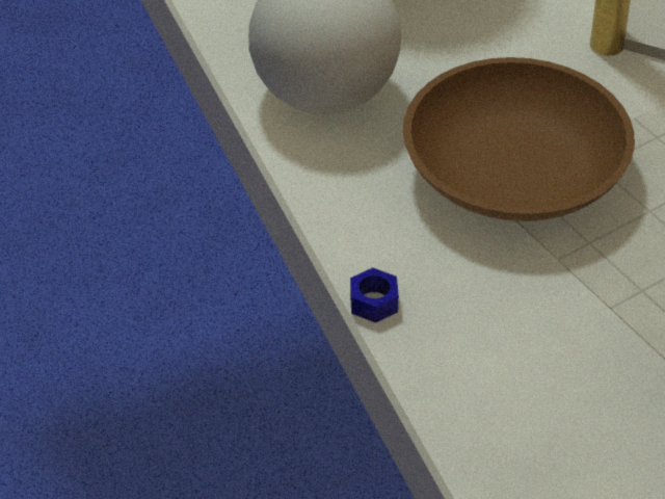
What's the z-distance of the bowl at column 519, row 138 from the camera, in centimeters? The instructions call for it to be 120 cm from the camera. 75.3 cm, roughly.
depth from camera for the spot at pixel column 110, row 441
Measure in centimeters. Its depth is about 148 cm.
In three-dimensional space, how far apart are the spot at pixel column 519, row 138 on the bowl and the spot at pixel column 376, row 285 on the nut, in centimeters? Straight line: 9.1 cm.
